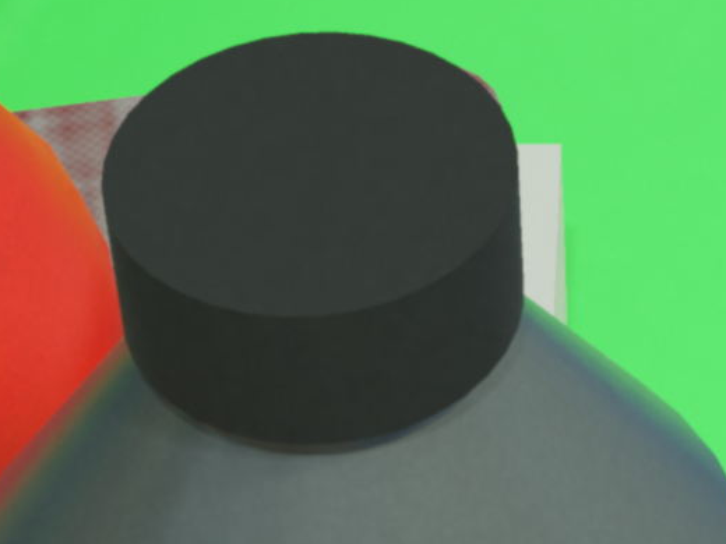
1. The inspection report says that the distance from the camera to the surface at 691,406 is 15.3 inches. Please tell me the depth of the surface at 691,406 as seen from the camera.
15.3 inches
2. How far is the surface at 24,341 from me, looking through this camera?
13.3 inches
